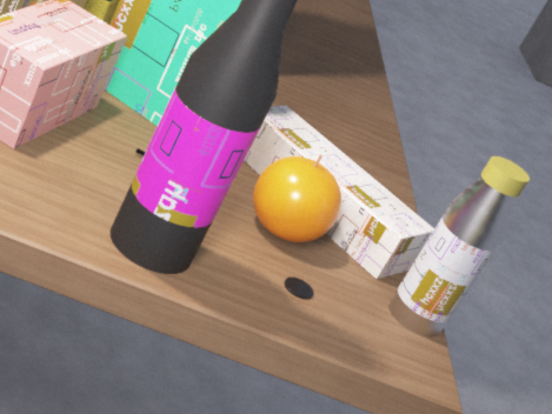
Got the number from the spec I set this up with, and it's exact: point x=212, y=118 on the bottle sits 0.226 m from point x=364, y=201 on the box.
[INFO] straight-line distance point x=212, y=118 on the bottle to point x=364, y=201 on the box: 0.226 m
